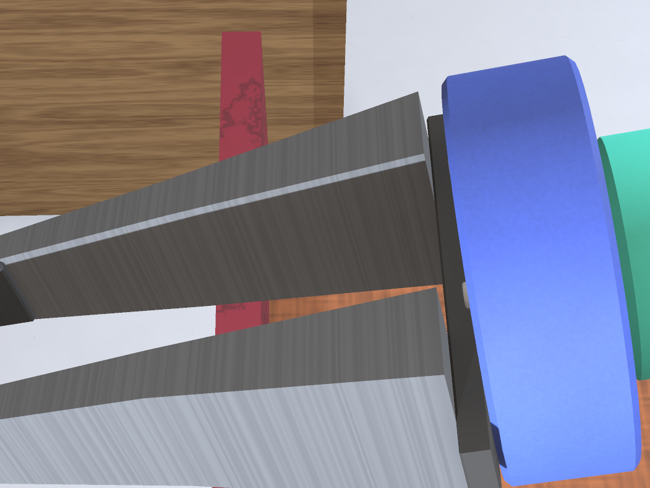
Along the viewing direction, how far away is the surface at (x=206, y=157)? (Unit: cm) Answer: It's 155.6 cm away.
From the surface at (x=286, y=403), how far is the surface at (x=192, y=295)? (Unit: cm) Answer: roughly 6.4 cm
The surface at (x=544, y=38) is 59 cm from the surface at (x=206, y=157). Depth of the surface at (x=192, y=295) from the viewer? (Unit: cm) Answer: 27.2 cm.
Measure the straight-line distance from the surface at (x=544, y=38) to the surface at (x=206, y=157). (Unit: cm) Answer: No need to estimate: it's 59 cm.
